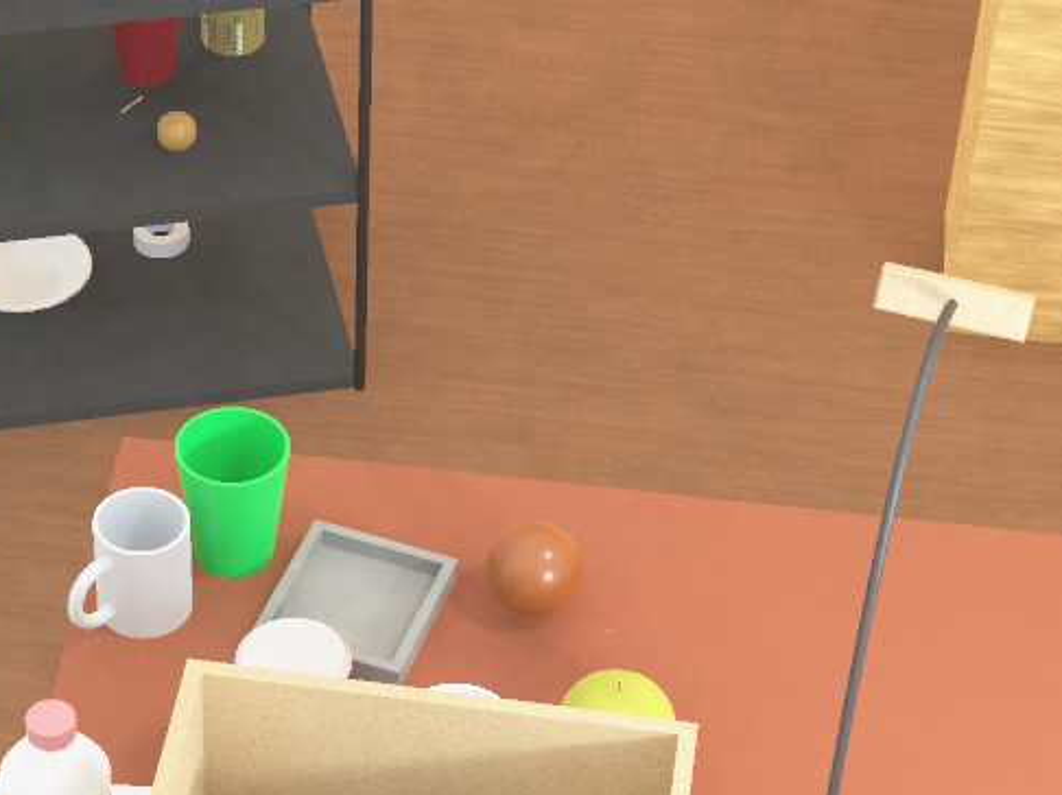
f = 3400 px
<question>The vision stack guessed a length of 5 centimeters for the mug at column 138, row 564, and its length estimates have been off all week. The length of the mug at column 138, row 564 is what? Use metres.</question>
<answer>0.1</answer>
